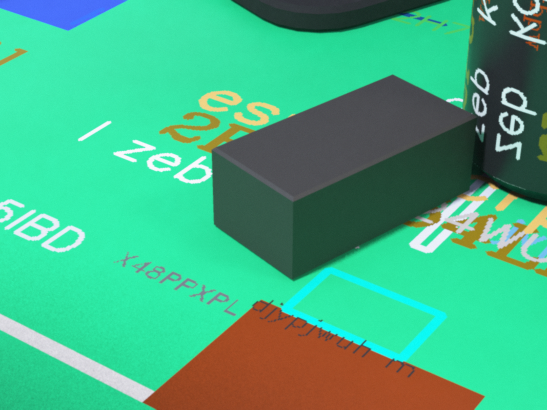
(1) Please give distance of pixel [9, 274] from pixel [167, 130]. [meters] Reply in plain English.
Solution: Around 0.08 m, point to point.
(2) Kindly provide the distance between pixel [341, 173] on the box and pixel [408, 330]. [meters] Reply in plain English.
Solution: ~0.04 m
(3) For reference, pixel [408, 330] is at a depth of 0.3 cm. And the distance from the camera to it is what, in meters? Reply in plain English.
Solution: It looks closer to 0.3 m, so I'd double-check that 0.3 cm.
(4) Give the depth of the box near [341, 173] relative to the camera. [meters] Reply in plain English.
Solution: I'd say 0.31 m.
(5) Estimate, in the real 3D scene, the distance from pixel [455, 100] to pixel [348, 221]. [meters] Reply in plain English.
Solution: I get 0.1 m.
